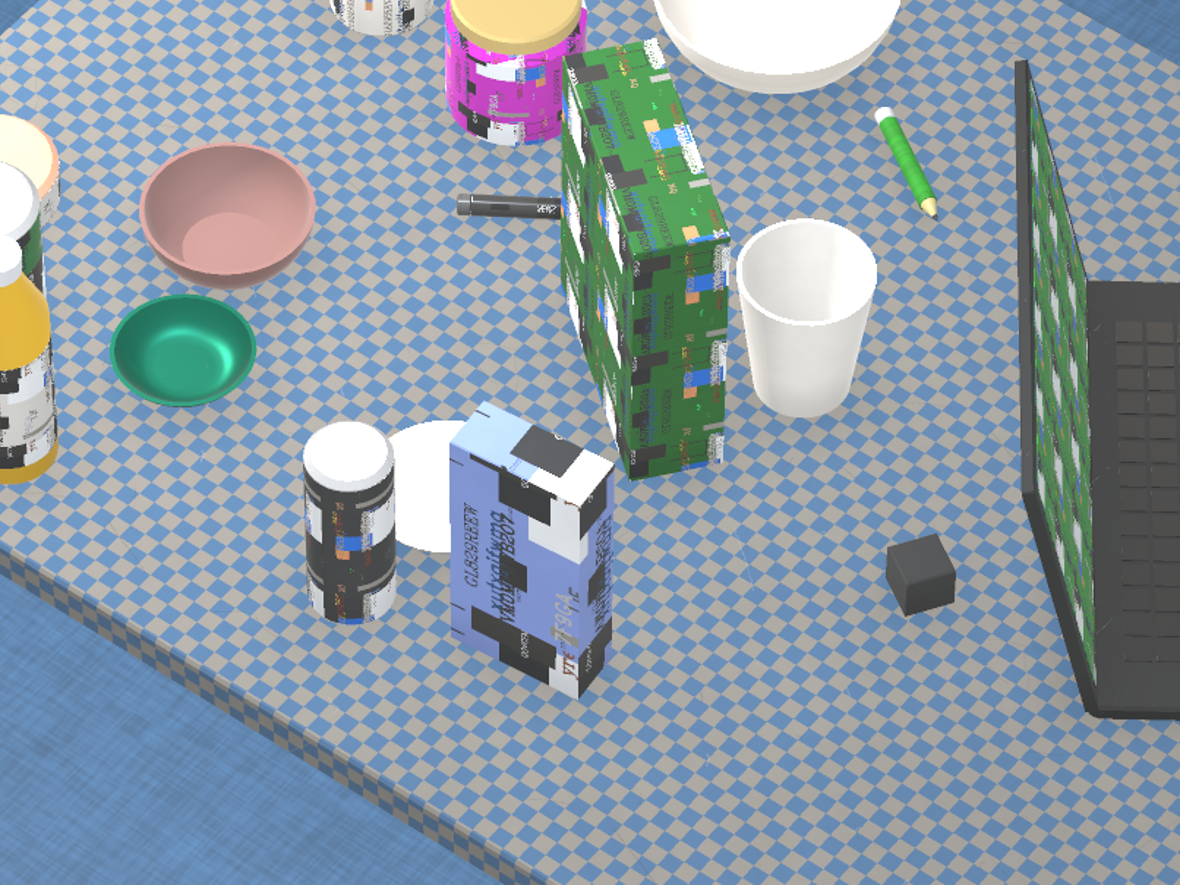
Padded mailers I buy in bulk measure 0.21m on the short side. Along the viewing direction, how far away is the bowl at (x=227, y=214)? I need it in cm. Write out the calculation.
True size: about 10.7 cm
Edges: (139, 216), (314, 216)
Size in the image = 314 - 139 = 175 px
Focal length: about 7790 px
Depth = focal length * true size / size in the image = 7790 * 10.7 / 175 = 476.3 cm
